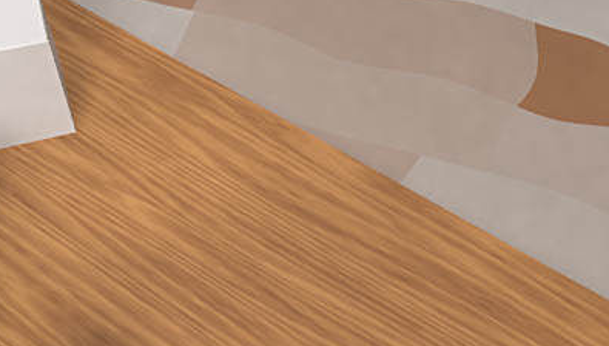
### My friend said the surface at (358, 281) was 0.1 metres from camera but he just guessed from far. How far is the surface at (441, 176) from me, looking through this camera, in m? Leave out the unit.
0.305

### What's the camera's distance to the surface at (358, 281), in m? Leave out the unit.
0.275

